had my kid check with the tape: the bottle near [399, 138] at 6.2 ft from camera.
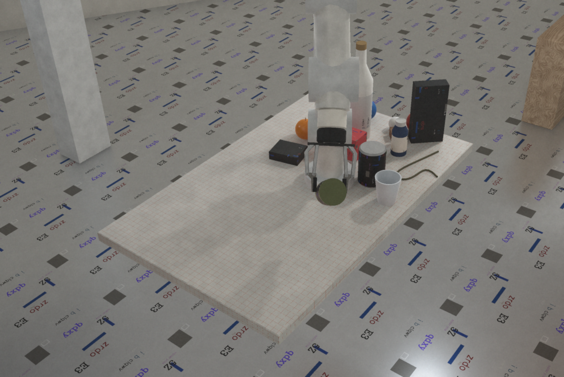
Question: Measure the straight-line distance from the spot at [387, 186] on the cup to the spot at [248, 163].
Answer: roughly 1.4 ft

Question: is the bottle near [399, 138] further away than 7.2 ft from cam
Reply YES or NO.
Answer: NO

